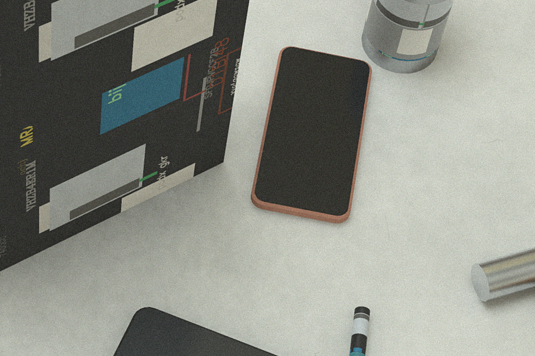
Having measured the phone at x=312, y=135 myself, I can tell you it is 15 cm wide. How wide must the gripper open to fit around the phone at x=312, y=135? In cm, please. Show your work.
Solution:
Actual size = 15.0 cm (your figure)
There's nothing to calculate: the width is 15.0 cm.
